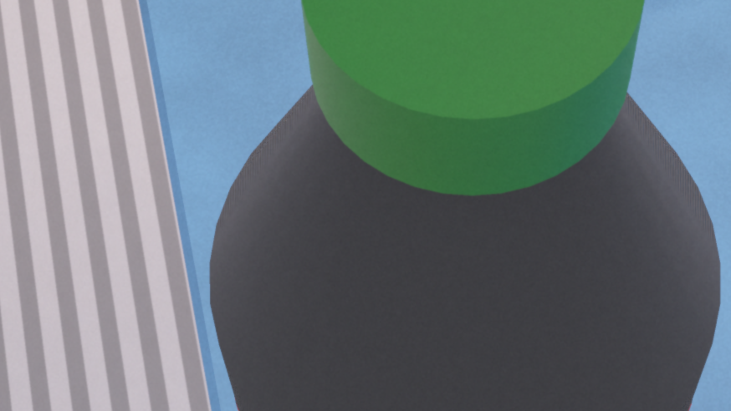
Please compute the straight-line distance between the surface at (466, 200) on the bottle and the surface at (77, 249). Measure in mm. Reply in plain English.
It's about 989 millimetres.

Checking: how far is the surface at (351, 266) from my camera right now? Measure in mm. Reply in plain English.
Roughly 160 millimetres.

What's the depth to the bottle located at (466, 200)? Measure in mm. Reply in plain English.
I'd estimate 148 millimetres.

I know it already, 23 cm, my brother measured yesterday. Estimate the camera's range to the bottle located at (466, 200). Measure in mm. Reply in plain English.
The answer is 230 millimetres.

